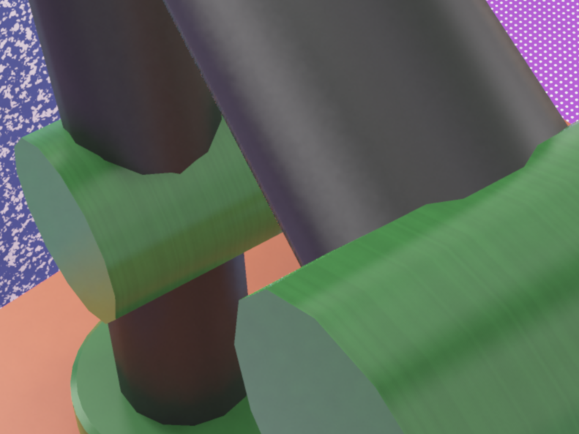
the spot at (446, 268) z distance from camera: 394 mm
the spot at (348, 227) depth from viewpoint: 432 mm
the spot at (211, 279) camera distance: 902 mm
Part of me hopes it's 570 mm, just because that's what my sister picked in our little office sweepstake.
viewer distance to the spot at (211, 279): 902 mm
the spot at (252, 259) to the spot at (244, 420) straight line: 151 mm
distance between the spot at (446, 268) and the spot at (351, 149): 53 mm
